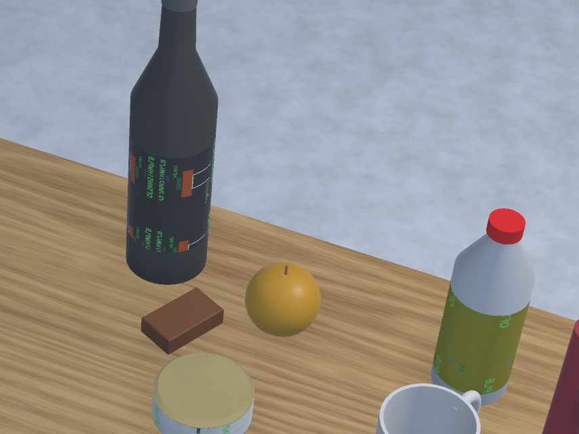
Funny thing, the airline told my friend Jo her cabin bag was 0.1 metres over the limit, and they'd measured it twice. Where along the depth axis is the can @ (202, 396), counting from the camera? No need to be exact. 1.3 metres.
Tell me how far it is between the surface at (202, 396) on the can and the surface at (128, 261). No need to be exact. 0.2 metres.
